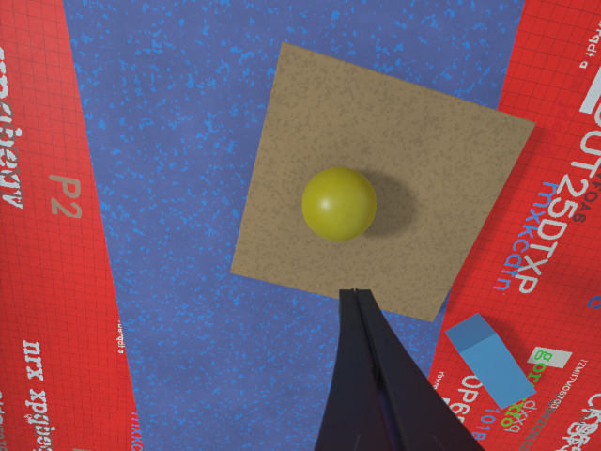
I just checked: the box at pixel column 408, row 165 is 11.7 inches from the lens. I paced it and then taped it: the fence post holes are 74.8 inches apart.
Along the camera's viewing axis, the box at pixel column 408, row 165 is 11.7 inches out.
